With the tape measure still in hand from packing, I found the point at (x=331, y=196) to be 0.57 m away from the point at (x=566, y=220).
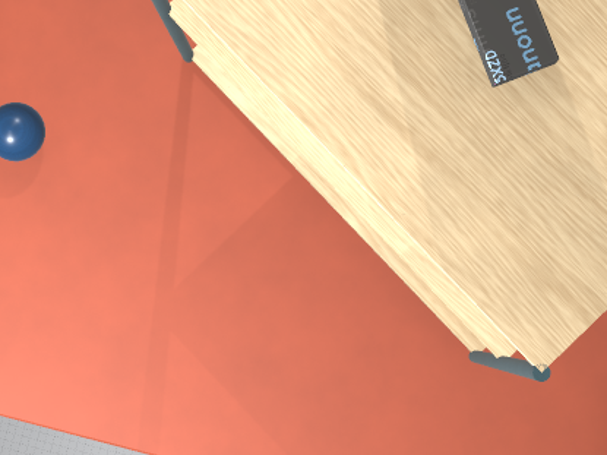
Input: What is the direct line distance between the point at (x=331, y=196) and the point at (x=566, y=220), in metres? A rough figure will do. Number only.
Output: 0.57
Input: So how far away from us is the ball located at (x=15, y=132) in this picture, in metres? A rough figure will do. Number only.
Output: 1.76
